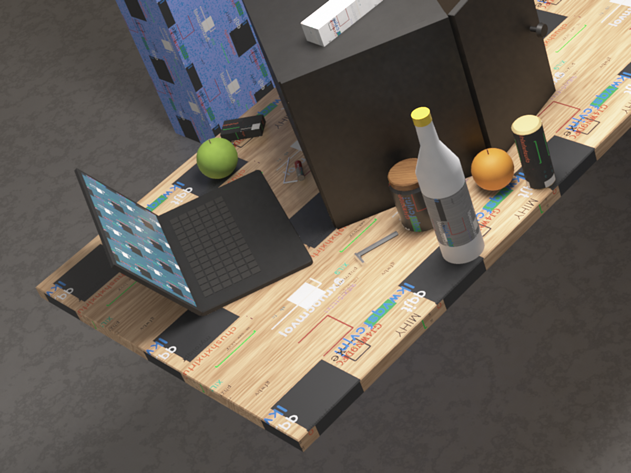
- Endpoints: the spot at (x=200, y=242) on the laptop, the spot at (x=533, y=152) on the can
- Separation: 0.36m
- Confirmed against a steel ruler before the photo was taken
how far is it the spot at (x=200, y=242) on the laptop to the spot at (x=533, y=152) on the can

0.36m.

